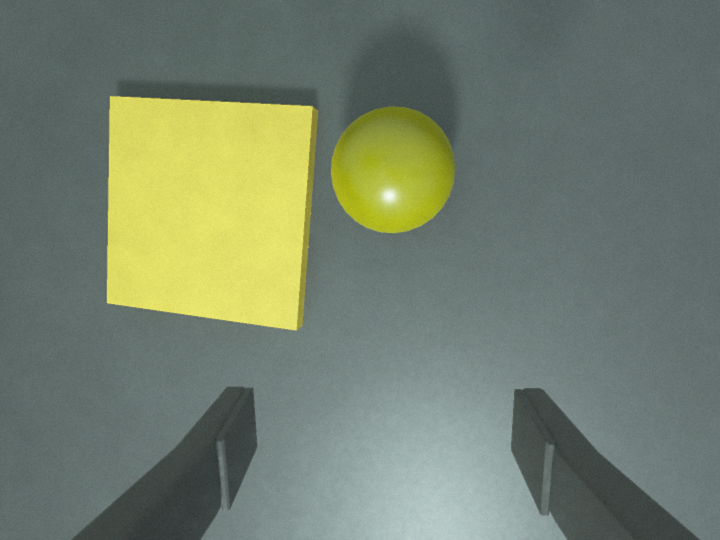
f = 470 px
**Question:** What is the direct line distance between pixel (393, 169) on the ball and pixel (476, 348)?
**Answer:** about 9.9 cm

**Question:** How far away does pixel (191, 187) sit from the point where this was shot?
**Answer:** about 22.8 cm

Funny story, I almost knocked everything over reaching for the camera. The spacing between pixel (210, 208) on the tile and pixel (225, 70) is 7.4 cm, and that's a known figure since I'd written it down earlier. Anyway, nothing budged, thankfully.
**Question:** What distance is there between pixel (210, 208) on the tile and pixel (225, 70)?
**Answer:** 7.4 cm

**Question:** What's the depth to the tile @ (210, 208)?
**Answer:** about 25 cm

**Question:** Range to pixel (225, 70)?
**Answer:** about 25 cm

